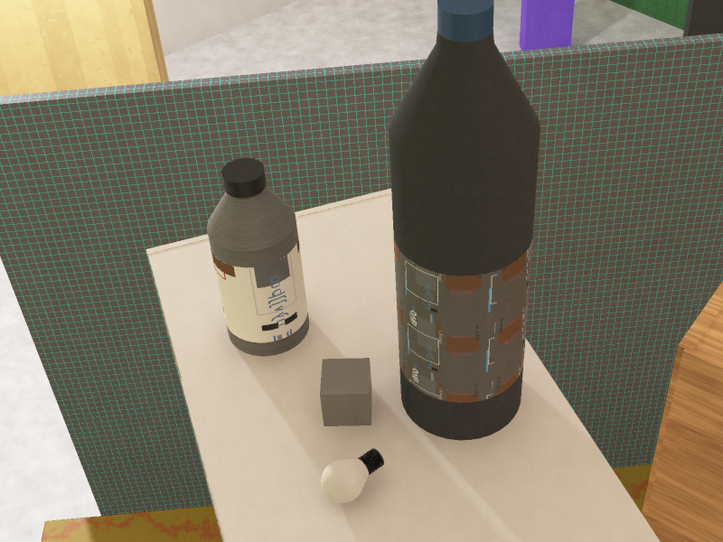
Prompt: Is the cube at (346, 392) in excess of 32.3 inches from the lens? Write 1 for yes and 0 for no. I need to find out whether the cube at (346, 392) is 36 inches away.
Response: 0

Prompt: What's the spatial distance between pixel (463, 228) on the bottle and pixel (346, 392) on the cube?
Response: Roughly 6.9 inches in a straight line.

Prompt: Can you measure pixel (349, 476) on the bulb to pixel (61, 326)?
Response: Just about 37.3 inches.

